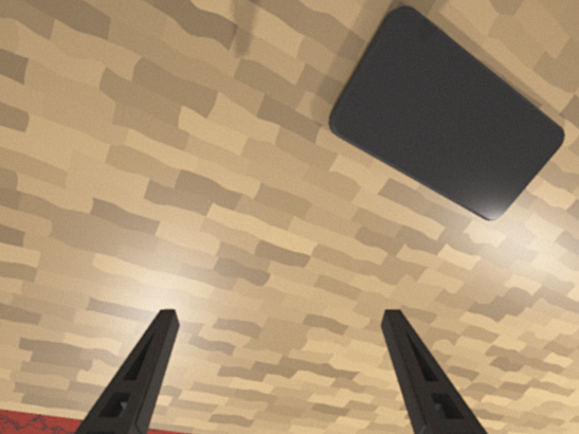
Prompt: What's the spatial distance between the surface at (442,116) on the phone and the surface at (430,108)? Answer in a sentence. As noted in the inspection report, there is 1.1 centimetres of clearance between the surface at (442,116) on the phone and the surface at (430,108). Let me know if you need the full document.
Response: It's 1.1 centimetres, as stated.

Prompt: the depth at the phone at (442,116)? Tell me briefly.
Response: 20 centimetres from the camera.

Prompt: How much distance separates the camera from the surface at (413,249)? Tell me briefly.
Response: 25.3 centimetres.

